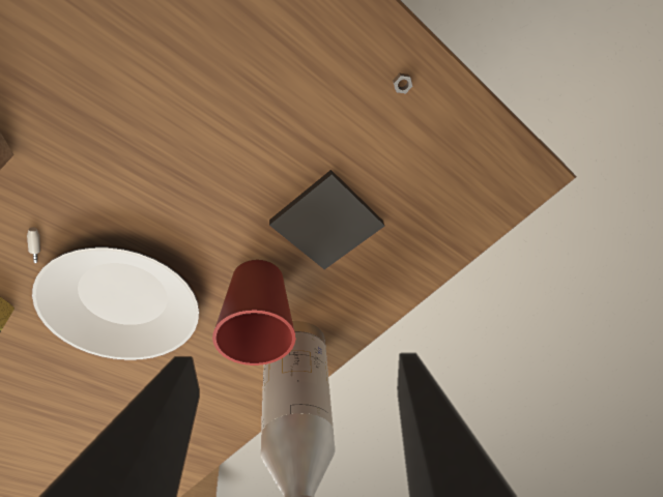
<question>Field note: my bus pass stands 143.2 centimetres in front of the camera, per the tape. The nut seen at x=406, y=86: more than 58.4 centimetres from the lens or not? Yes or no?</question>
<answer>No</answer>
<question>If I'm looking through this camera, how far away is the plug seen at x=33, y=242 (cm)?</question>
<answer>43 centimetres</answer>
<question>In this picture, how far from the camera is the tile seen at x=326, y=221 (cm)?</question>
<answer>44.2 centimetres</answer>
